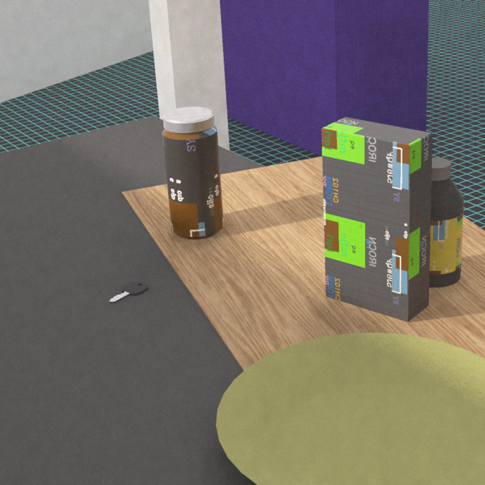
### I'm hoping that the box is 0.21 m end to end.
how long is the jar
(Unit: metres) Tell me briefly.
The span of the jar along its longest direction is 0.15 m.

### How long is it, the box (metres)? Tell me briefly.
The span of the box along its longest direction is 0.18 m.

